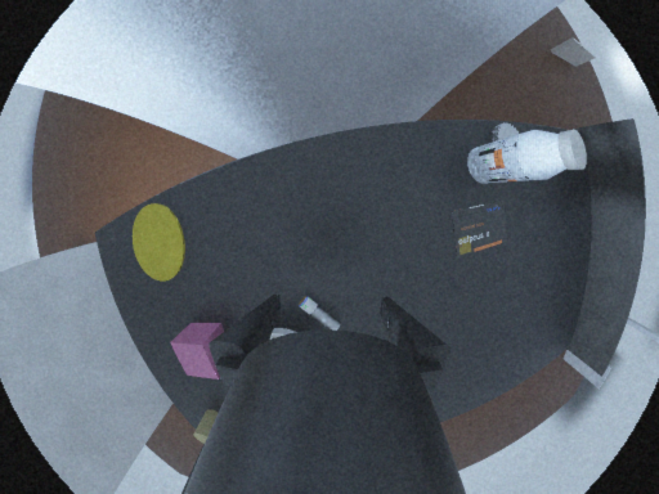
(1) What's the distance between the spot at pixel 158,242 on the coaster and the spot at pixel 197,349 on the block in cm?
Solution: Roughly 14.2 centimetres.
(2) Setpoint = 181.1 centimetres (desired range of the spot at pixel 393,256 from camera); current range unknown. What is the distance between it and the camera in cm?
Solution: Around 22.9 centimetres.
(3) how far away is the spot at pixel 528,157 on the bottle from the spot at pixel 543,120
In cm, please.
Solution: approx 199.7 centimetres
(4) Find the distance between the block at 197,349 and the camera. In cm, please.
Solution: The camera is 19.8 centimetres from the block at 197,349.
